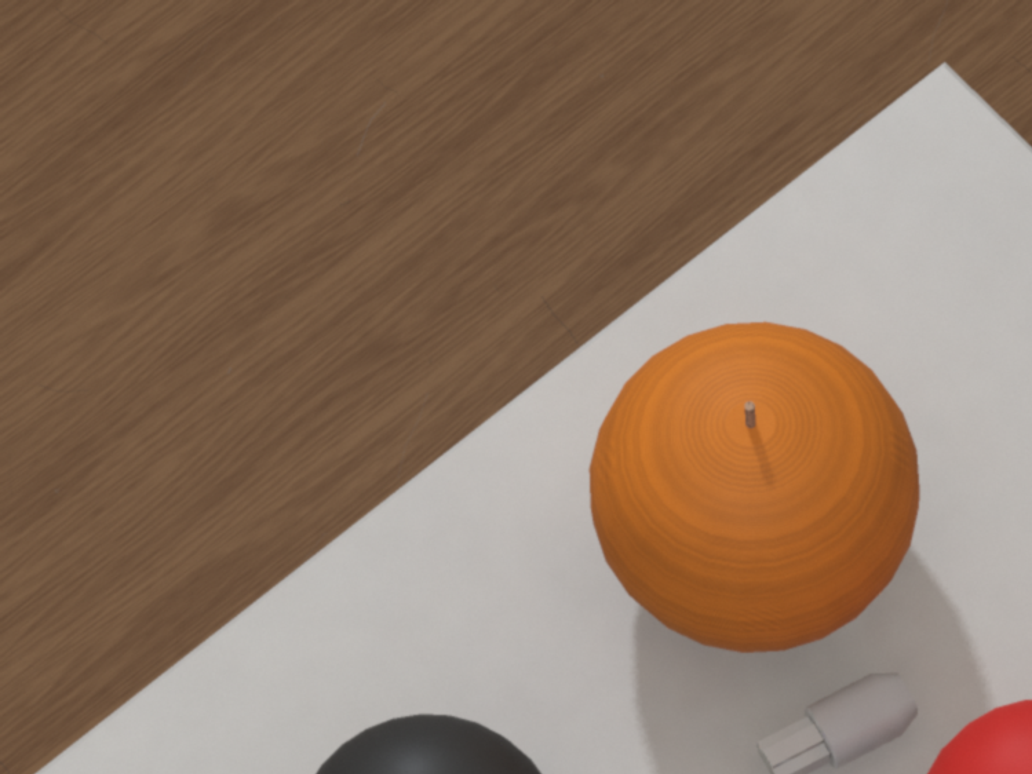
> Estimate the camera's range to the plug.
around 98 cm
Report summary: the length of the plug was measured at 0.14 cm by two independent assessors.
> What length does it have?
Roughly 4.1 cm. The 0.14 cm figure must have the wrong number or unit.
